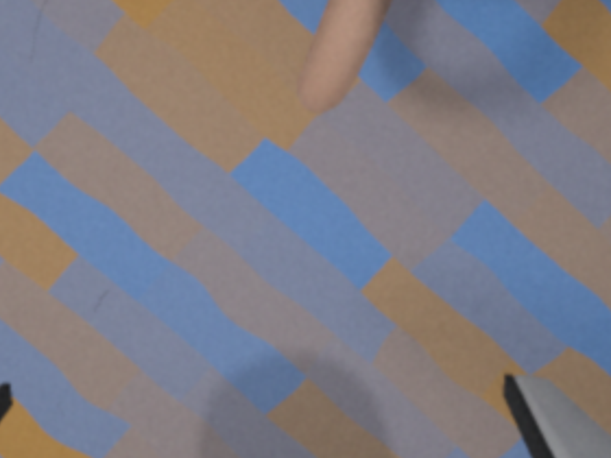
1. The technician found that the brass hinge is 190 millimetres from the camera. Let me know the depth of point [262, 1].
The camera is 182 millimetres from point [262, 1].
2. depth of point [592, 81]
About 189 millimetres from the camera.
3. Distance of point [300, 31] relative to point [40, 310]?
111 millimetres or so.
